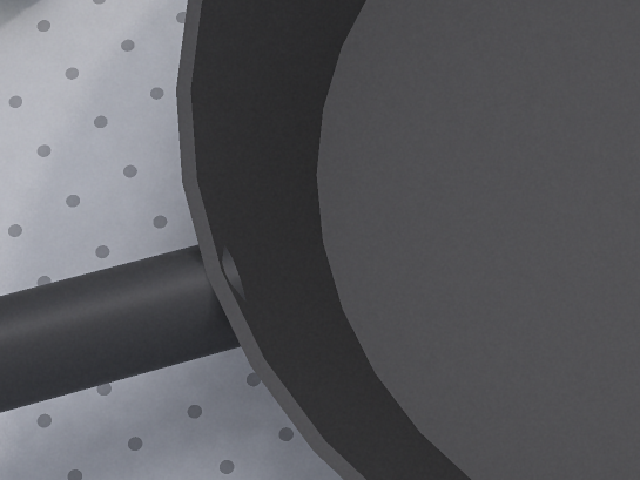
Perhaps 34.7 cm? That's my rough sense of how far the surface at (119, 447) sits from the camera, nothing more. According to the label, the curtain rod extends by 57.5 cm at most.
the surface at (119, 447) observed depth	47.9 cm.
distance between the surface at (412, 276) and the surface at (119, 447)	7.2 cm.
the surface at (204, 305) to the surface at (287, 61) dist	7.3 cm.
